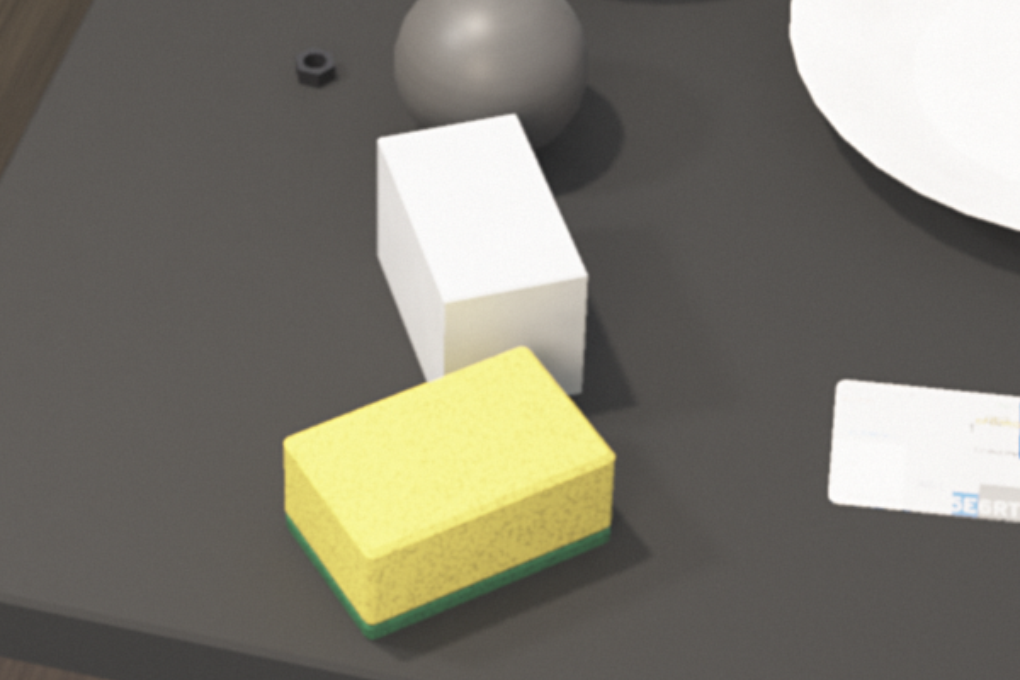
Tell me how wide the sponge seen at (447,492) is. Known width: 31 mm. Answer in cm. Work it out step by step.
Real size = 3.1 cm (given)
So the width is 3.1 cm.
